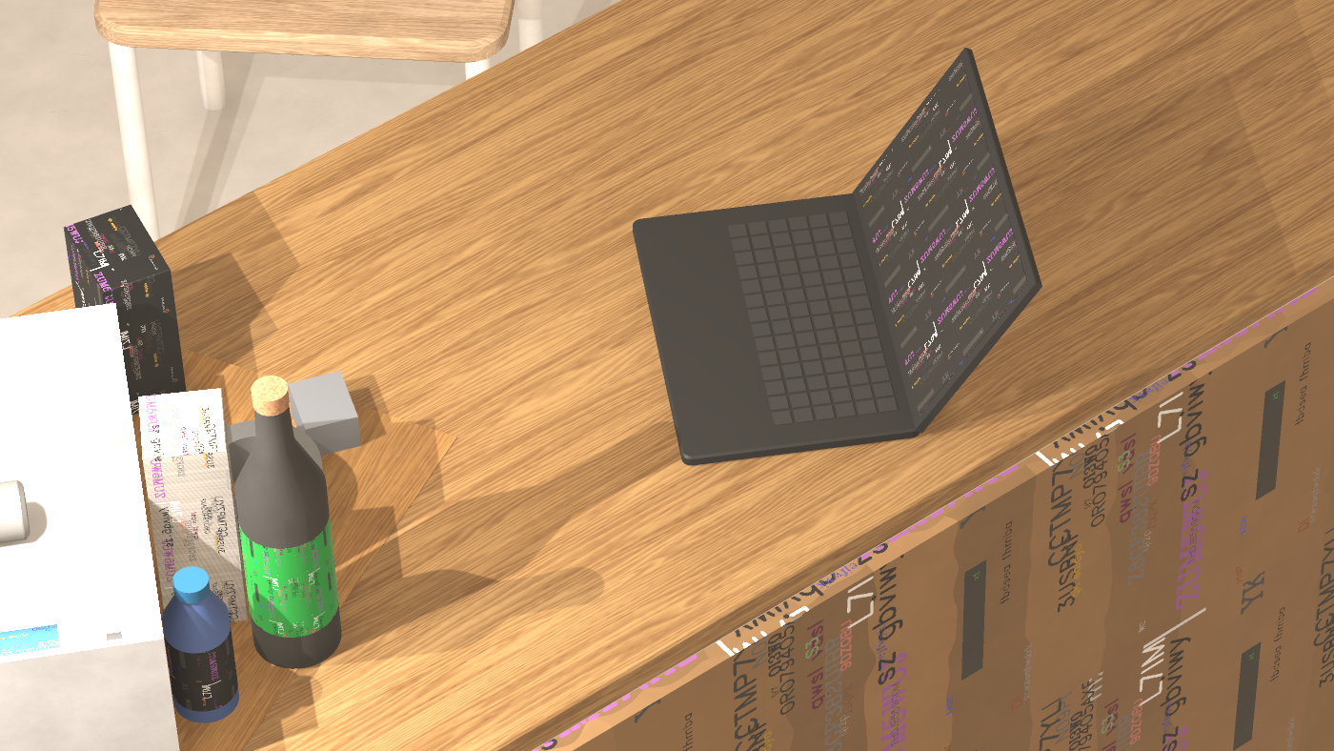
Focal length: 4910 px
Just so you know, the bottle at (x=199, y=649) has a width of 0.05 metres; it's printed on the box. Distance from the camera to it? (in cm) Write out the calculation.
Actual span = 5.0 cm (your figure)
Opposite edges: (165, 649), (232, 640)
Span in the image = sqrt((232 - 165)**2 + (649 - 640)**2) = 68 px
Distance = focal length * actual span / span in the image = 4910 * 5.0 / 68 = 361.0 cm
